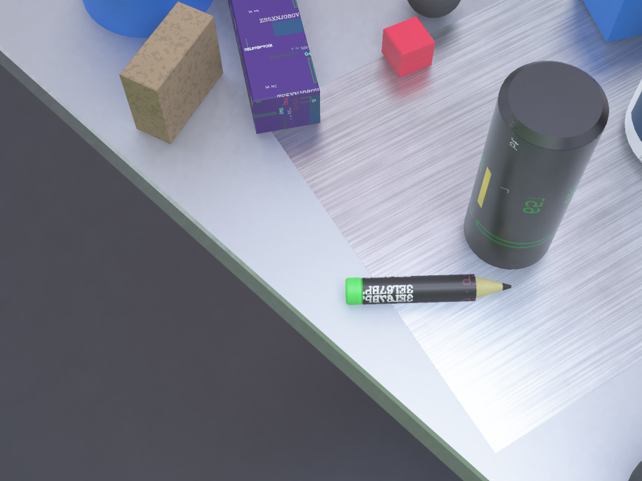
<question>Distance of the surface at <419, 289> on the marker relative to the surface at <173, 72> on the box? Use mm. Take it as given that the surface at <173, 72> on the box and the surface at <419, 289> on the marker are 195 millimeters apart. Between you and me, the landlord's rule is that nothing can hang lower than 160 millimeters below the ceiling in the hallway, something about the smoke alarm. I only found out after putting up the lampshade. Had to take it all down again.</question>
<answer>195</answer>
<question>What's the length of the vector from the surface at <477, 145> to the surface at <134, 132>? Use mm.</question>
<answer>221</answer>
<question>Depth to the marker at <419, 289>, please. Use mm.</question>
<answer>514</answer>
